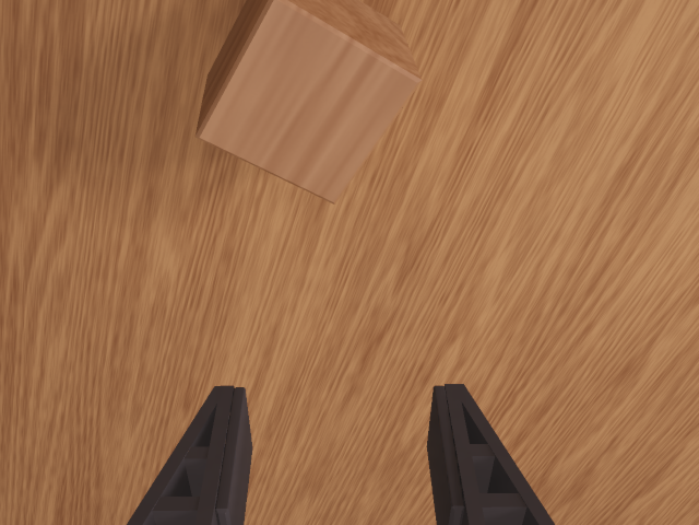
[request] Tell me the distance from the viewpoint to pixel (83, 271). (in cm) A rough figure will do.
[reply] 30 centimetres.
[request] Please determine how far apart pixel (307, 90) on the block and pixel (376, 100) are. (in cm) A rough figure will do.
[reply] 2 centimetres.
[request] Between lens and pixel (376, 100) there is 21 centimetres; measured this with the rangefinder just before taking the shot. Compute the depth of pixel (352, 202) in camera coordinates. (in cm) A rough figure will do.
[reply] 29 centimetres.
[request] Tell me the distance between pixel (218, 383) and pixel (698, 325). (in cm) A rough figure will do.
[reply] 24 centimetres.
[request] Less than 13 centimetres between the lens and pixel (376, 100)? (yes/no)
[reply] No.
